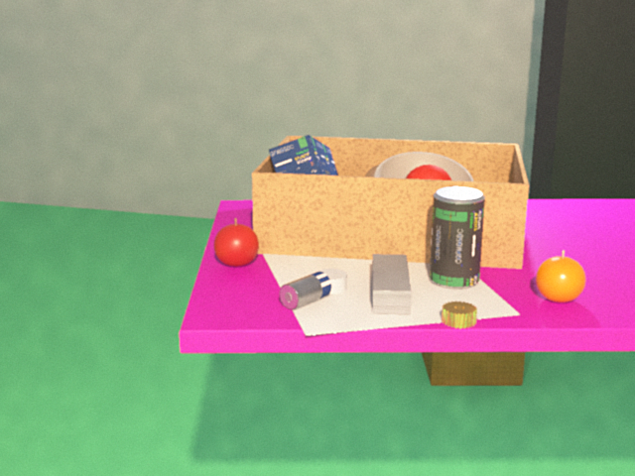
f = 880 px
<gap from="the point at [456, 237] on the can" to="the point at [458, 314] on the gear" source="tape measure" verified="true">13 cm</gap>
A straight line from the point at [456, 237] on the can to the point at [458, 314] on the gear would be 13 cm long.
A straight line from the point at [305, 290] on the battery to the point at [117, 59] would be 340 cm long.
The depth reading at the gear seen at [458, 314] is 102 cm.
